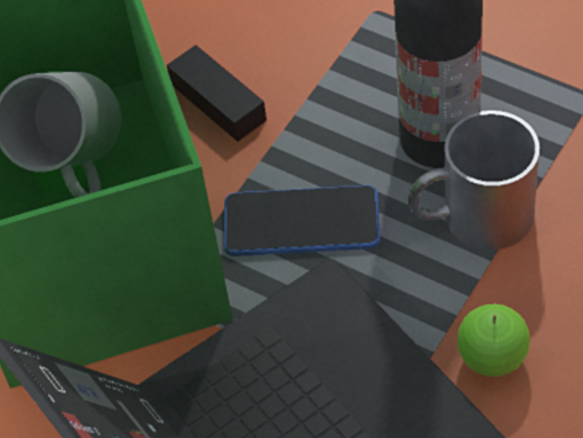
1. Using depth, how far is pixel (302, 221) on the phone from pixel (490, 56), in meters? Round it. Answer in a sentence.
A straight line from pixel (302, 221) on the phone to pixel (490, 56) would be 0.3 m long.
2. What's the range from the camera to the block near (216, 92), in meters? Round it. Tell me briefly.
The block near (216, 92) sits 1.6 m from the camera.
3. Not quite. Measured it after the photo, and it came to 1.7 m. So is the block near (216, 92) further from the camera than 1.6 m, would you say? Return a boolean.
True
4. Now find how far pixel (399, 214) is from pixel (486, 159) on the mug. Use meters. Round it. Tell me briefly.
Straight-line distance, pixel (486, 159) on the mug to pixel (399, 214): 0.1 m.
